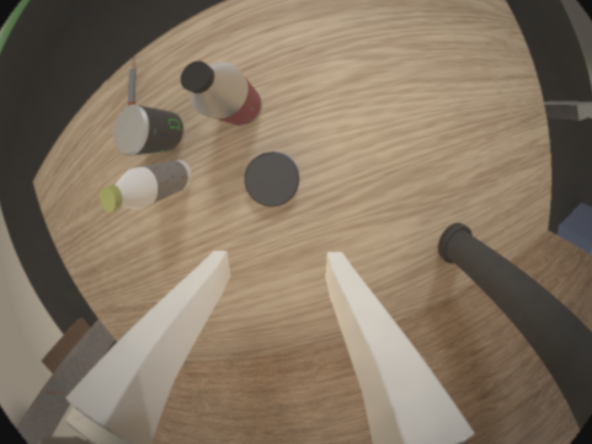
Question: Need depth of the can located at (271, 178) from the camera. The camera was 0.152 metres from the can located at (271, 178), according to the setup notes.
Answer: You said it's 0.152 metres.

